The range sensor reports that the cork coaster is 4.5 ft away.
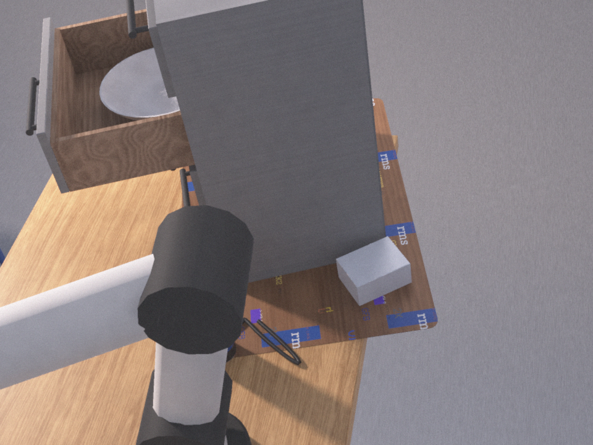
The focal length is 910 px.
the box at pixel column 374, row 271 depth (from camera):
4 ft
